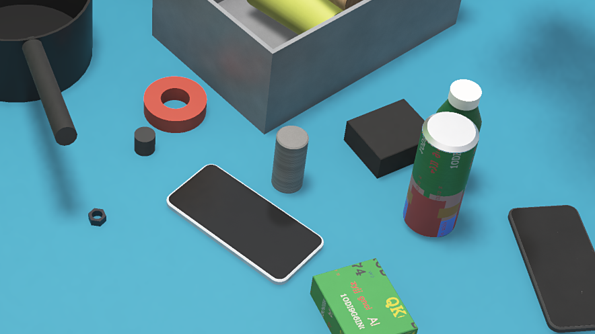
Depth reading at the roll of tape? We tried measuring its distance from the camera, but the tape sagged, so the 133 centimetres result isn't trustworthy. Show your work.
Physical size ≈ 6.8 cm
Endpoints: (143, 104), (206, 104)
Size in the image = 206 - 143 = 63 px
Focal length ≈ 1270 px
Depth = focal length * physical size / size in the image = 1270 * 6.8 / 63 = 137.1 cm
